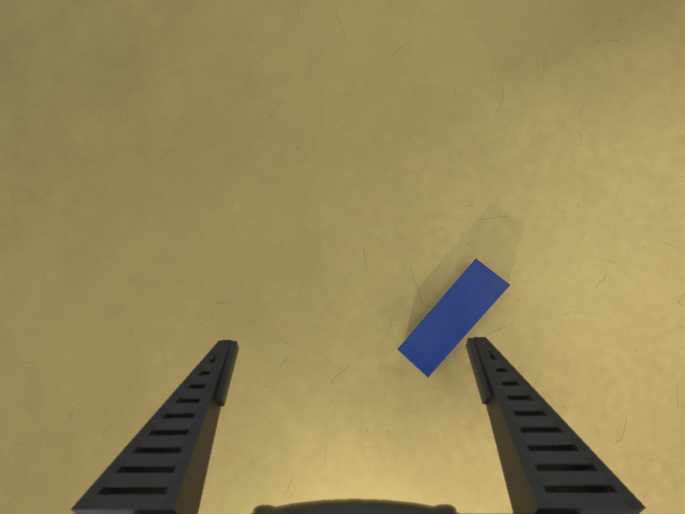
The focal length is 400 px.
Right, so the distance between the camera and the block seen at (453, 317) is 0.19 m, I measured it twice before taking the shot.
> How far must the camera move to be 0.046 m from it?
0.144 m.
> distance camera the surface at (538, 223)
0.2 m.
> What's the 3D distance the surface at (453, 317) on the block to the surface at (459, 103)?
0.117 m.
